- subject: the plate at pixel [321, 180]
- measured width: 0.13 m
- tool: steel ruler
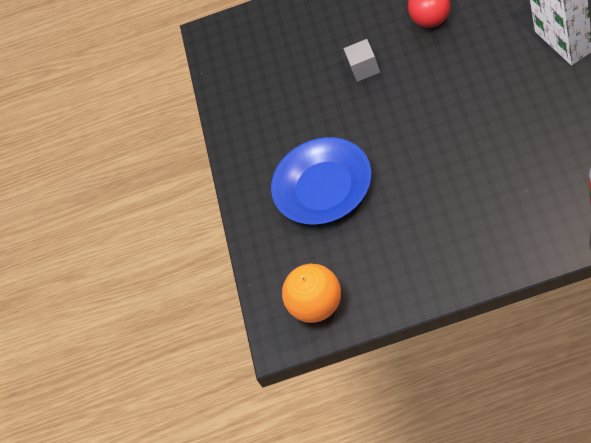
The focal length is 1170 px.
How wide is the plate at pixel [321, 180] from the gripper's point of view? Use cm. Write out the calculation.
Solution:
Physical size ≈ 13.0 cm (from the question)
No estimate is needed, so the answer is 13.0 cm.
